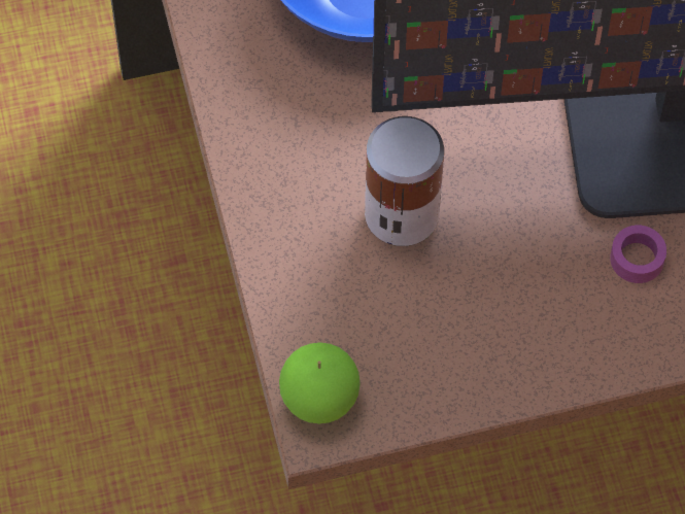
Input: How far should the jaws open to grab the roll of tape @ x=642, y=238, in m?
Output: 0.05 m wide.
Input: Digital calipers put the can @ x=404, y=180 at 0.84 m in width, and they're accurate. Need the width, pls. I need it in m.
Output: That 0.84 m doesn't fit this picture. I'd estimate 0.06 m.
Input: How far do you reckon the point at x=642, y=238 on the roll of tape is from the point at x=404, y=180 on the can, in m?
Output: It comes to 0.24 m.
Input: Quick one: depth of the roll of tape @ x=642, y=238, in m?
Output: It's 2.16 m away.
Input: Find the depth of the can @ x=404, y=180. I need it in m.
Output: The depth is 2.06 m.
